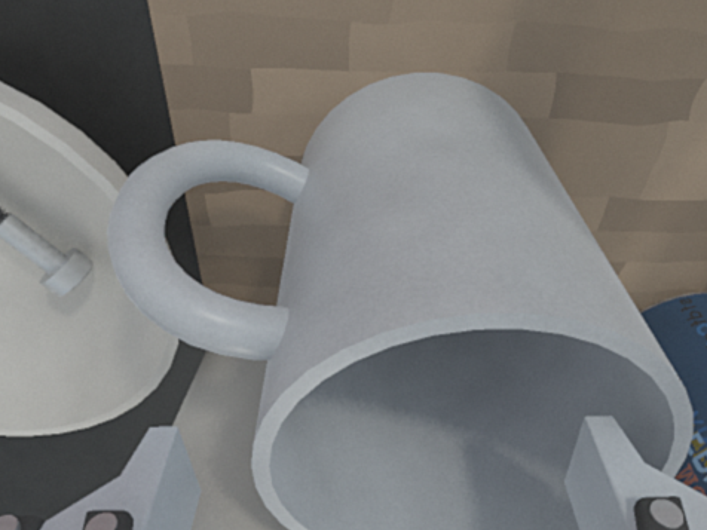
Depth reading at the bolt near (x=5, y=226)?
About 16.9 centimetres.
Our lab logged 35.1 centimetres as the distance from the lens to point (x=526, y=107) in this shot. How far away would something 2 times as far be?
70.2 centimetres.
